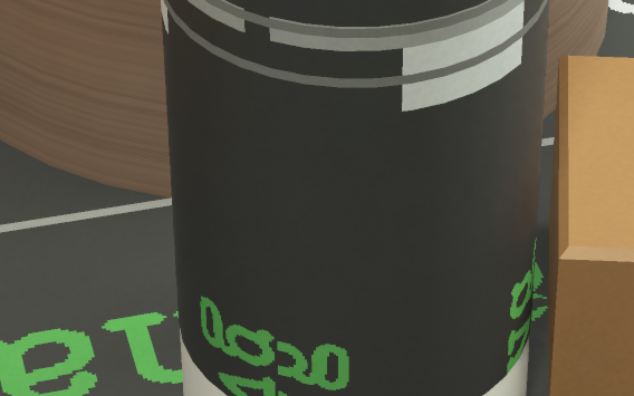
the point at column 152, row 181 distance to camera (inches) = 15
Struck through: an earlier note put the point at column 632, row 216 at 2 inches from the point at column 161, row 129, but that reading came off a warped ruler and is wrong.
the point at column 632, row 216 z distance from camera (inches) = 13
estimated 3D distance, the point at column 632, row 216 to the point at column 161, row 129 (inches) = 3
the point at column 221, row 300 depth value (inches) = 12
